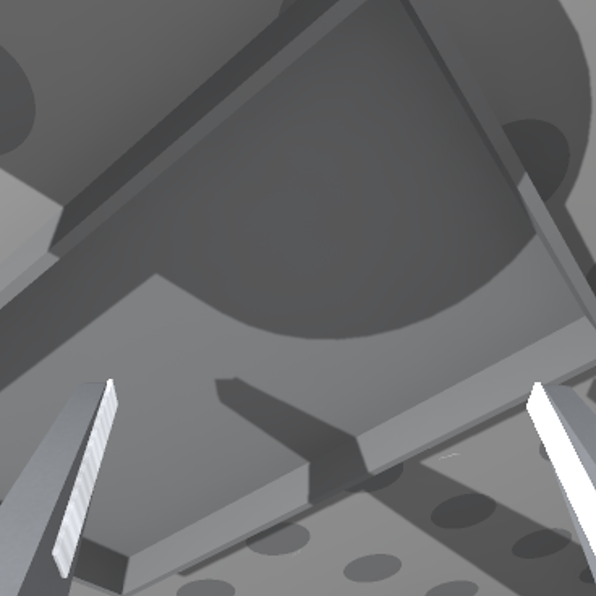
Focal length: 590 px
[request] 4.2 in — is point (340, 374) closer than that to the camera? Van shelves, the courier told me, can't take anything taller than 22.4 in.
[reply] No
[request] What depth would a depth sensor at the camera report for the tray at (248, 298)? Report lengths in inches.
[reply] Estimated at 5.1 in.
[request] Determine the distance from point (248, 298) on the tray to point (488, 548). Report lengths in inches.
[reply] About 6.2 in.
